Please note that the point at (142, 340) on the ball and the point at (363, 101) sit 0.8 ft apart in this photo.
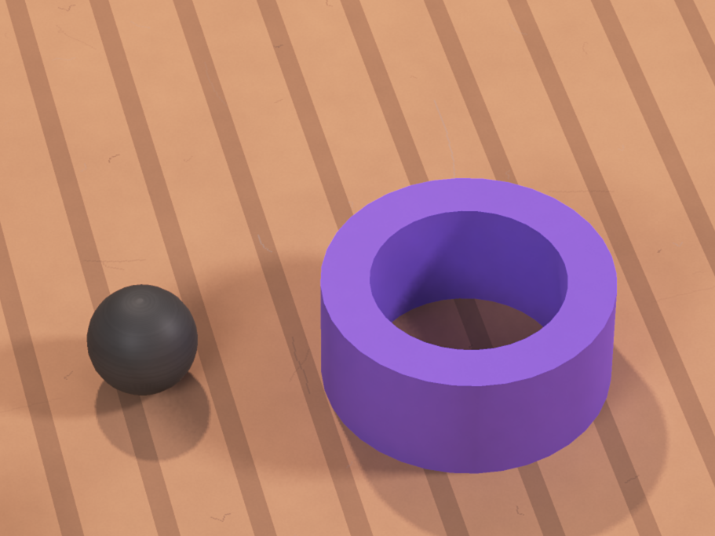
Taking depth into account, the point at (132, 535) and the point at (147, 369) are 0.3 ft apart.
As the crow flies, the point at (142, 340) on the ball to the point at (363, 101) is 0.8 ft.
